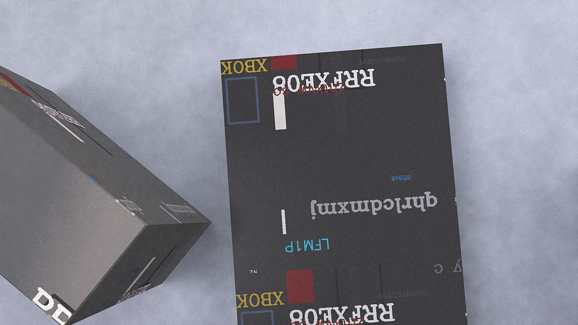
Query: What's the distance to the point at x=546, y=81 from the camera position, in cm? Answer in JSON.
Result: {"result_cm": 53.3}
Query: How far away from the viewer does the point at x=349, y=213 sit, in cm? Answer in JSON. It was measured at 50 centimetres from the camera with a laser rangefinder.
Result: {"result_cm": 50}
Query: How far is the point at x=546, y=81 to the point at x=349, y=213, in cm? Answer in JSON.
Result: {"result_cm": 18.3}
